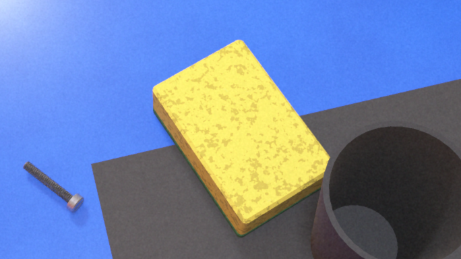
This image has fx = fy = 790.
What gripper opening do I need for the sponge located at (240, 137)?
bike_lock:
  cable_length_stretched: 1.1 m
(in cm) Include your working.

Depth ≈ 47.2 cm
Opposite edges: (191, 168), (288, 103)
Span in pixels = √((288 - 191)² + (168 - 103)²) = 117 px
True span = depth · span in pixels / focal length = 47.2 · 117 / 790 = 7.0 cm
